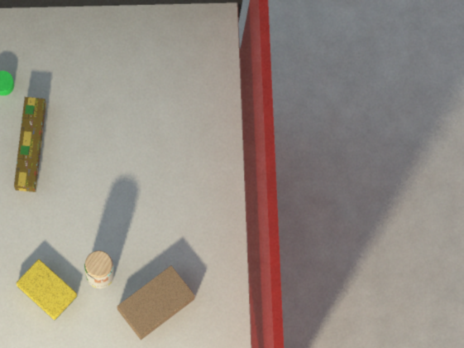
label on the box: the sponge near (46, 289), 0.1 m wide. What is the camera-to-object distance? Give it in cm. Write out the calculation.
Actual size ≈ 10.0 cm (your figure)
Edges: (34, 302), (58, 276)
Size in the image = √((58 − 34)² + (302 − 276)²) = 35 px
Focal length ≈ 1500 px
Depth = focal length × actual size / size in the image = 1500 × 10.0 / 35 = 428.6 cm
